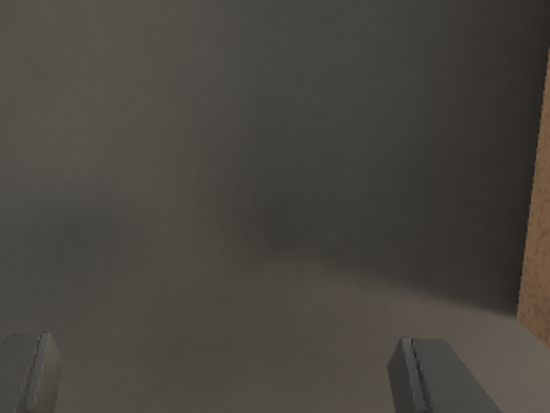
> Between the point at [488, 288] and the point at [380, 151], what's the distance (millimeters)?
54 mm
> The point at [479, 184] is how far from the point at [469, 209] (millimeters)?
8 mm
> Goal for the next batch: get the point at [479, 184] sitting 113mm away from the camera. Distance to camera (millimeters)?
177 mm
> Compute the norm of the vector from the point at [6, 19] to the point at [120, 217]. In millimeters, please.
68 mm
